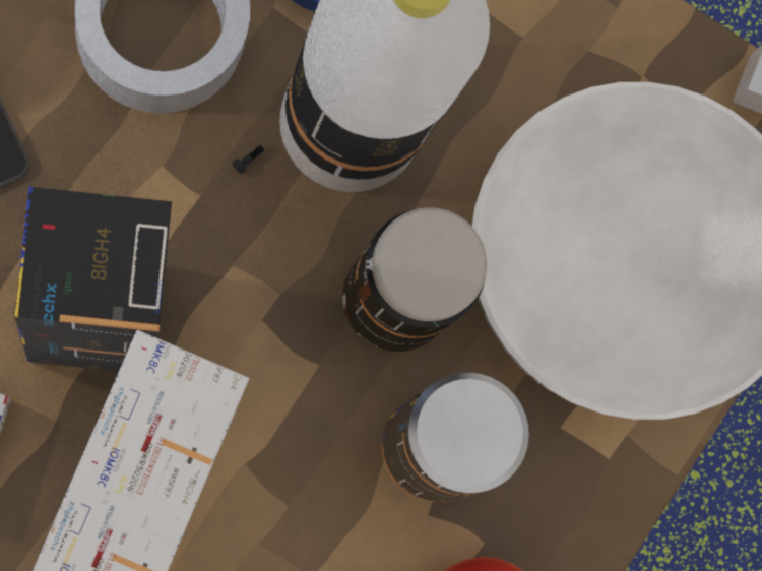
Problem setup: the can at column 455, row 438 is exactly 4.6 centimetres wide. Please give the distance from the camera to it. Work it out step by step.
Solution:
Physical size ≈ 4.6 cm, as given
Edge pixels: (438, 380), (470, 494)
Size in the image = √((470 - 438)² + (494 - 380)²) = 118 px
Focal length ≈ 2170 px
Distance = focal length × physical size / size in the image = 2170 × 4.6 / 118 = 84.6 cm
